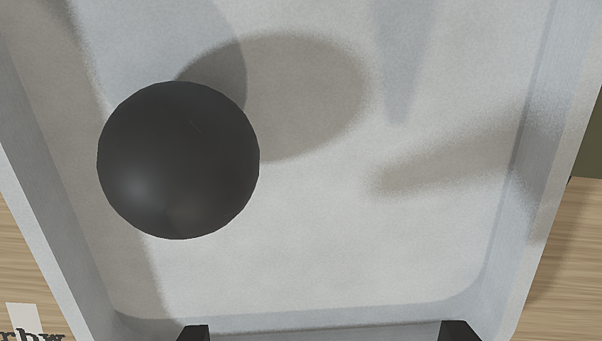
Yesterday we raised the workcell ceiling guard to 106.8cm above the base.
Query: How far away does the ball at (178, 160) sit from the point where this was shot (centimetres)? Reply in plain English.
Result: It's roughly 11.2cm from the lens.
